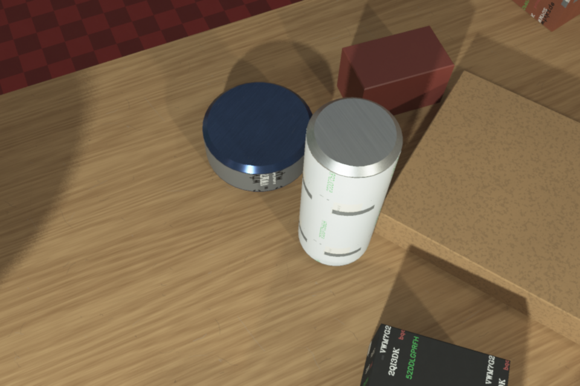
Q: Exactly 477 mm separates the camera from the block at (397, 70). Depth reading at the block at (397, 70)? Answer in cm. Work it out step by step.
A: Distance = 47.7 cm (your figure)
There's nothing to calculate: the depth is 47.7 cm.
